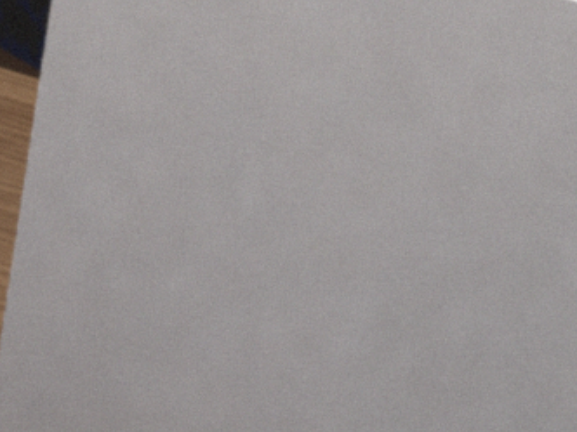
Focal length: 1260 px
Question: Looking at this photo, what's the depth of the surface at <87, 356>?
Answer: 18 inches

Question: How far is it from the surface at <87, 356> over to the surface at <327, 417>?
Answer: 3.6 inches

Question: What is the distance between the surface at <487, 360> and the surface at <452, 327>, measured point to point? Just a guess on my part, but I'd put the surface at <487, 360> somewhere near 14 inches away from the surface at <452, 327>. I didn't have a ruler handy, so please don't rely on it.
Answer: 0.6 inches

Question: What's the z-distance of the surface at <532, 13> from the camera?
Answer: 14.3 inches

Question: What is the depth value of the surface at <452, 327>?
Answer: 15.9 inches

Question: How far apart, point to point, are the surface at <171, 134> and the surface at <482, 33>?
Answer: 4.2 inches

